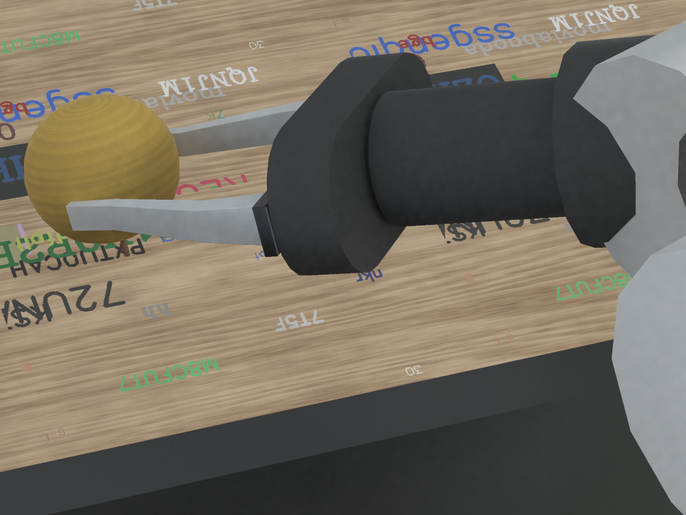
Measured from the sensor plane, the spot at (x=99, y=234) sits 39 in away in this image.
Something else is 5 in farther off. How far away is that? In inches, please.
44 in.
